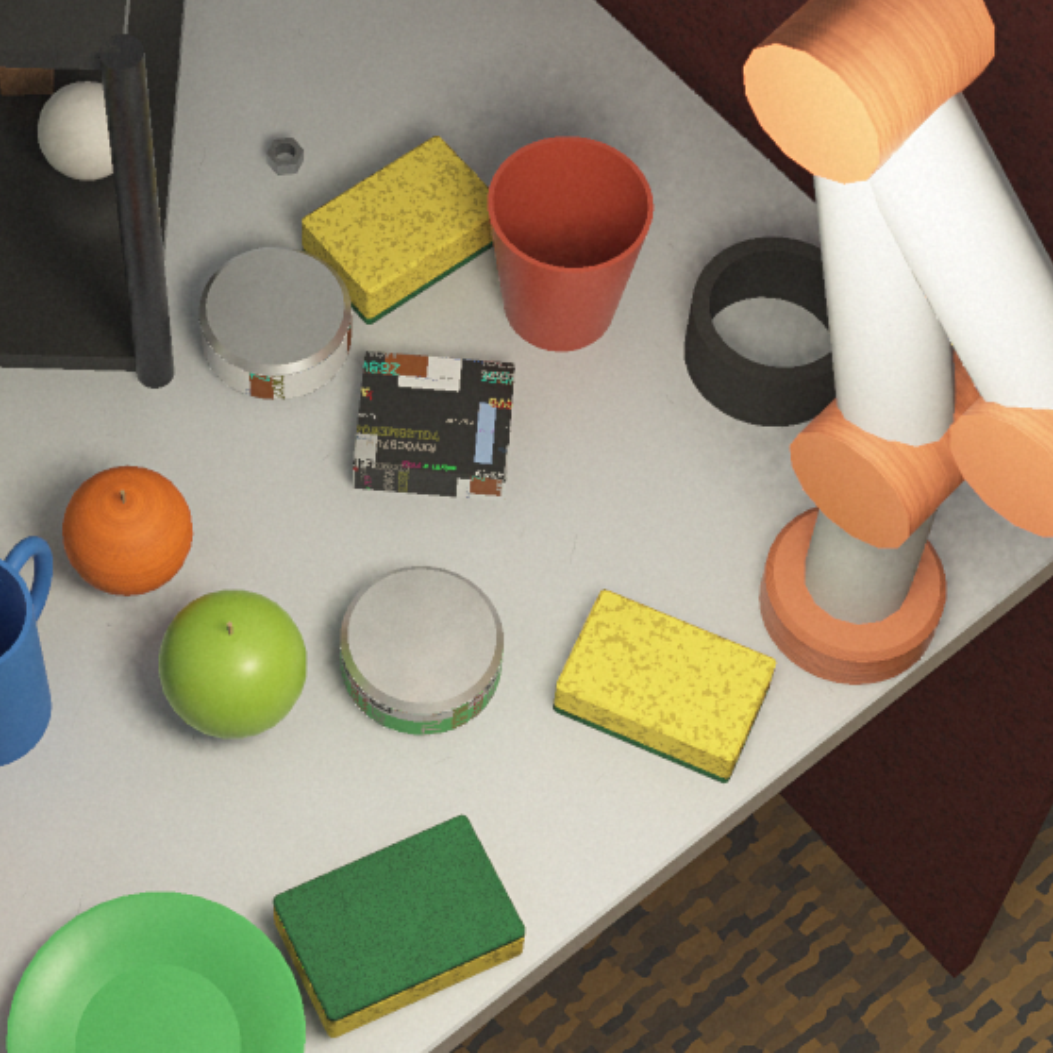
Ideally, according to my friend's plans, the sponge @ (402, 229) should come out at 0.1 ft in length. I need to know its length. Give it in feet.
0.3
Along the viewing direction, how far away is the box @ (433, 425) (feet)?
5.3
